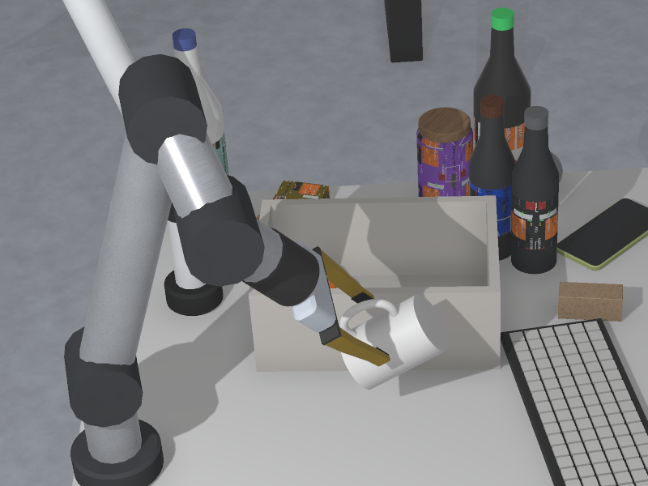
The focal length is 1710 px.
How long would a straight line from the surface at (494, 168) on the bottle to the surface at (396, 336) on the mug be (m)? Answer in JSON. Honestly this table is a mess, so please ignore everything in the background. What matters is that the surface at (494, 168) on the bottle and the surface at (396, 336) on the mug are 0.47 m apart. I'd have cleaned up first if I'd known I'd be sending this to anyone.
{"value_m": 0.47}

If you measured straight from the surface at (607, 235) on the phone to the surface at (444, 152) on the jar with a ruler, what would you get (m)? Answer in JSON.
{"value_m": 0.33}

